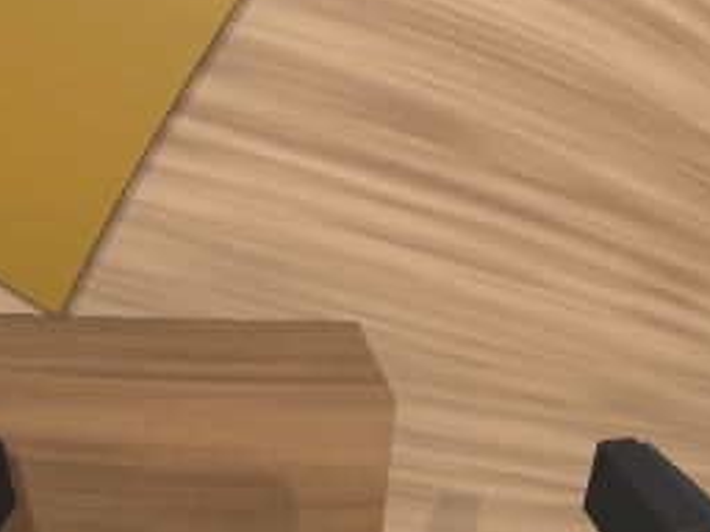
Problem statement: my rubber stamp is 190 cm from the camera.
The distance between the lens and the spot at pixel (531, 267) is 14.5 cm.
